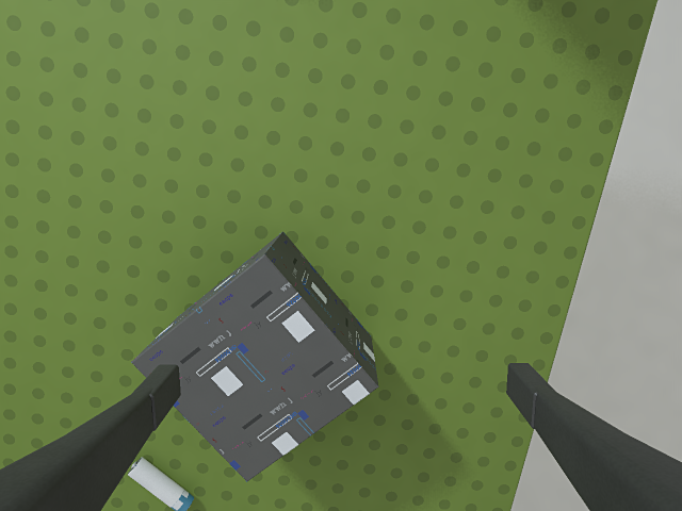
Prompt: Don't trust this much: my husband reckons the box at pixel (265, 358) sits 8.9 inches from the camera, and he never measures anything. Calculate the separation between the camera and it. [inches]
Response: It's roughly 9.6 inches from the lens.

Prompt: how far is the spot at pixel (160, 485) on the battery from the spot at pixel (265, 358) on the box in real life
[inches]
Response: 6.6 inches

